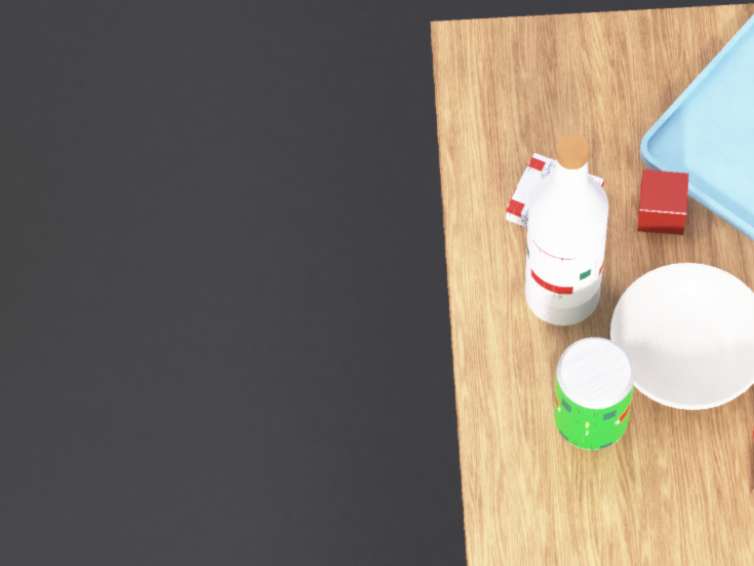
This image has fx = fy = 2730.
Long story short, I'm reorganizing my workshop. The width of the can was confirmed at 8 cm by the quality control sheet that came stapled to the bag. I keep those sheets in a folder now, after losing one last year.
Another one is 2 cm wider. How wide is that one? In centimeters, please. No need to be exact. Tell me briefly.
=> That would be 10 cm.
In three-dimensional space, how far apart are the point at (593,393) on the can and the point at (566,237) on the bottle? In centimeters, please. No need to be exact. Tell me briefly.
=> It comes to 17 cm.
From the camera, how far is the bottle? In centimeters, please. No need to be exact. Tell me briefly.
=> That's 291 cm.
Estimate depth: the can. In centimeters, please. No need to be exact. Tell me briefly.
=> It's 292 cm away.
